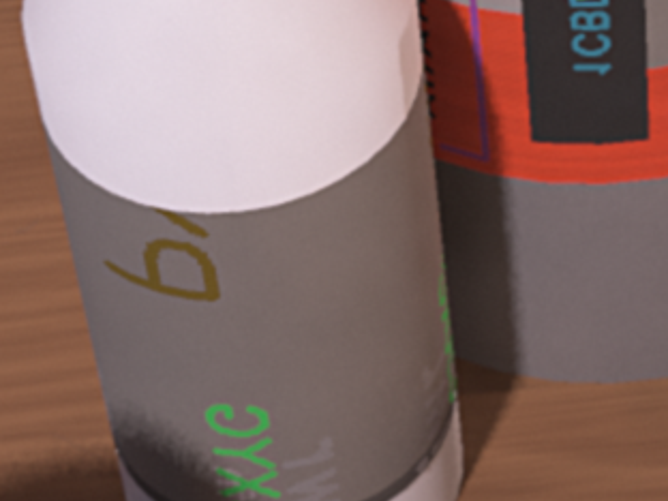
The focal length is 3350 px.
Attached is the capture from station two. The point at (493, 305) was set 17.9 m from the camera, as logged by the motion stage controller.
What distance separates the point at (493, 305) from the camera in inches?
17.9 m can't be right. It looks like about 17.9 inches.

